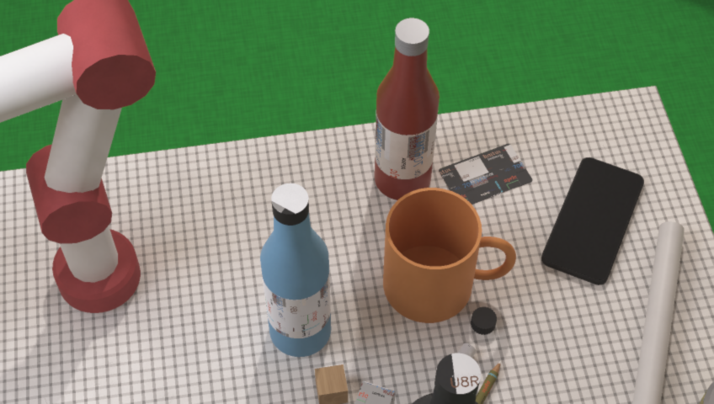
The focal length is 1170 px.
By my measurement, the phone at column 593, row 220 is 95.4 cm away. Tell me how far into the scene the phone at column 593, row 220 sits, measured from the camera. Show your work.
Distance from the camera: about 95.4 cm (from the question)
No estimate is needed, so the answer is 95.4 cm.
